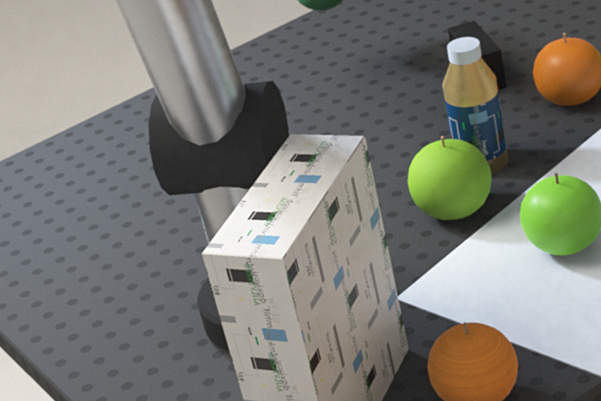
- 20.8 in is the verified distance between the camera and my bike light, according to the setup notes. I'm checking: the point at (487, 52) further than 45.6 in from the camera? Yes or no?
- Yes
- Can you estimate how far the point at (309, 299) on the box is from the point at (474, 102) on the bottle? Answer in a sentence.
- Between the point at (474, 102) on the bottle and the point at (309, 299) on the box, the distance is 16.1 in.
